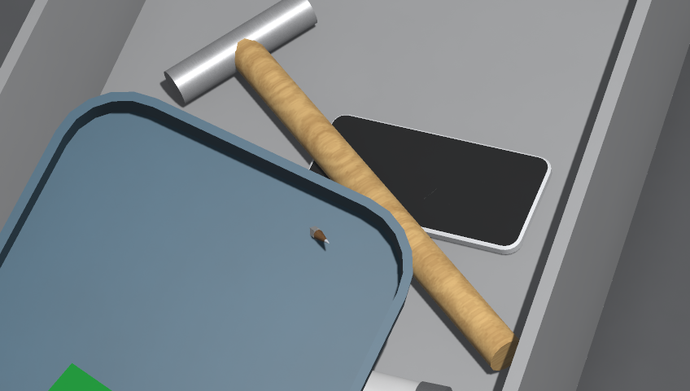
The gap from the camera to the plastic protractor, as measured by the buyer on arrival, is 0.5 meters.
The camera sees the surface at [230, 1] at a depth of 1.7 meters.
